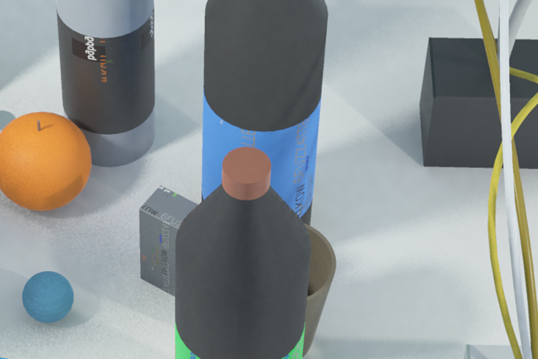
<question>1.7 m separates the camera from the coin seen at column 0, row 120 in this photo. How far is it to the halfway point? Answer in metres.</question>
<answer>0.85</answer>
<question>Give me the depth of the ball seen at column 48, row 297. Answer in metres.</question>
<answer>1.54</answer>
